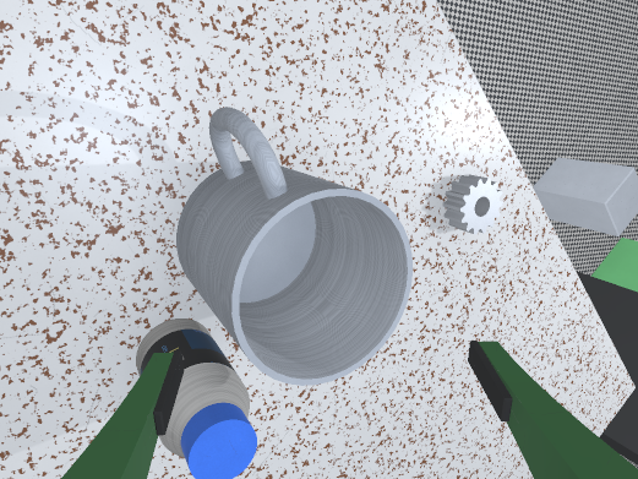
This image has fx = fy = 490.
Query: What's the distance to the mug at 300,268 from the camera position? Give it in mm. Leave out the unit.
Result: 306
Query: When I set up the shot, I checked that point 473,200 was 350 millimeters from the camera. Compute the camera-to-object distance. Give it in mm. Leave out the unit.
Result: 350
